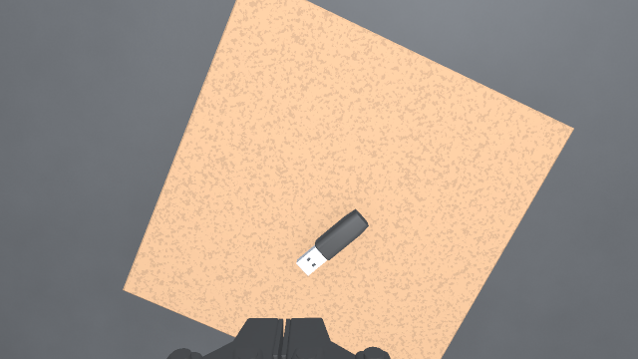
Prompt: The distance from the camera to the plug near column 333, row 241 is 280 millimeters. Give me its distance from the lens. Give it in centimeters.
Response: Depth: 28 centimetres.

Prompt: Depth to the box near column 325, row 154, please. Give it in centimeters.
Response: Depth: 28.3 centimetres.

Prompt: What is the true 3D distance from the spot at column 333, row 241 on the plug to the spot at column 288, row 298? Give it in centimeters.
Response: It comes to 5.6 centimetres.

